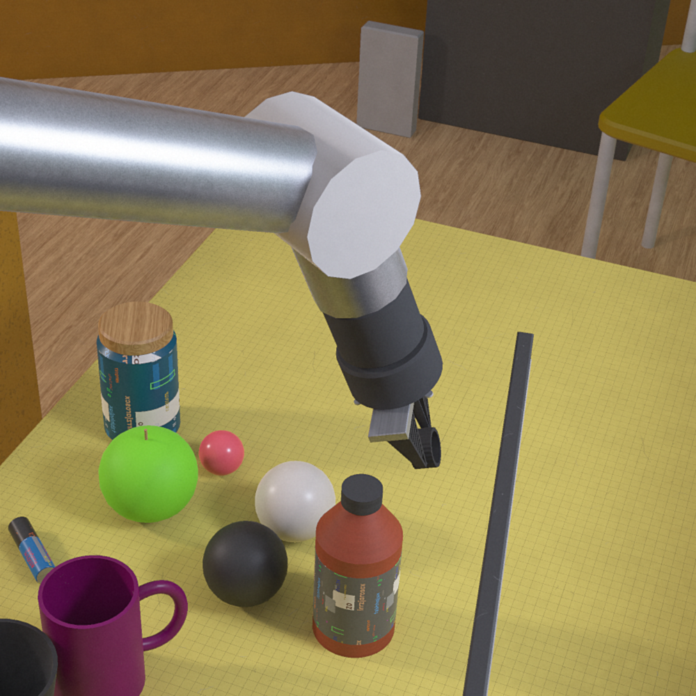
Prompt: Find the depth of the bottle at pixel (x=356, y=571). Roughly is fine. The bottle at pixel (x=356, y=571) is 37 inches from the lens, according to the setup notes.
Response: 37 inches

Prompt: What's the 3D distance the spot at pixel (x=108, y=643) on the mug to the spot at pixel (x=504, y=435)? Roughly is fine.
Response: 18 inches

